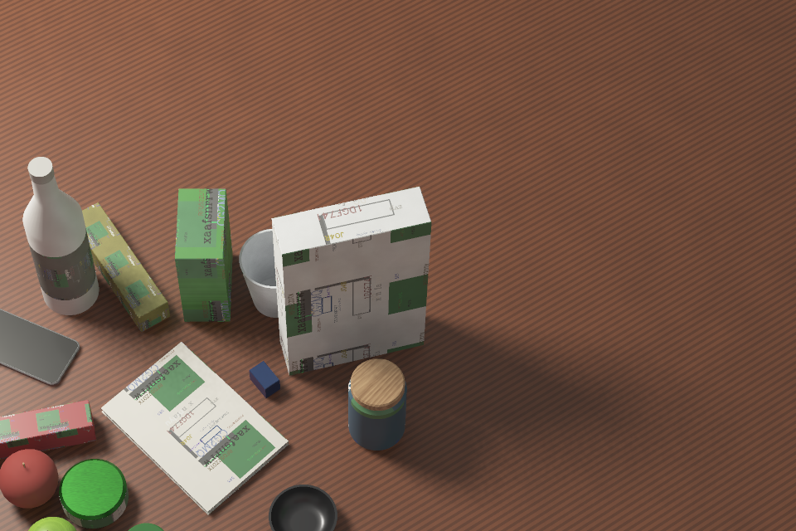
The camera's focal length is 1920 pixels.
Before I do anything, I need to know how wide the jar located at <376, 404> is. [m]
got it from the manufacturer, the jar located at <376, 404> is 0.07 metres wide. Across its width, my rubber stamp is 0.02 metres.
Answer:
0.07 metres.
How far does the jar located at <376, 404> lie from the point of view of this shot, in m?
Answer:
2.33 metres.
